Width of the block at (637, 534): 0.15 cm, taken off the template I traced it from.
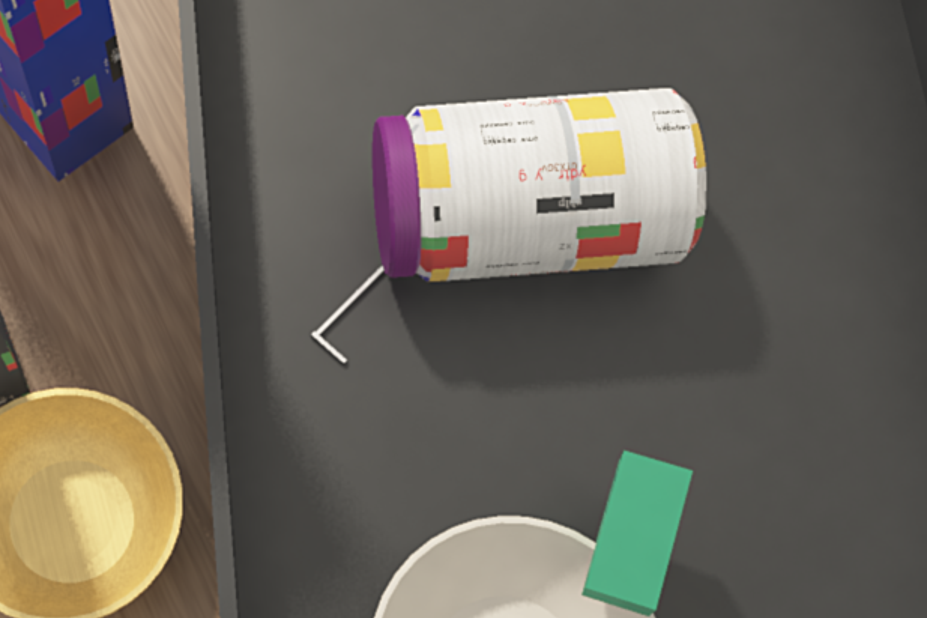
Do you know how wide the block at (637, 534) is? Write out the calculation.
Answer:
0.15 cm can't be right, so I'll go by the picture.
Depth ~ 68.5 cm
Edge pixels: (601, 523), (672, 543)
Size in the image = sqrt((672 - 601)**2 + (543 - 523)**2) = 74 px
Focal length ~ 1540 px
Actual size = depth * size in the image / focal length = 68.5 * 74 / 1540 = 3.3 cm
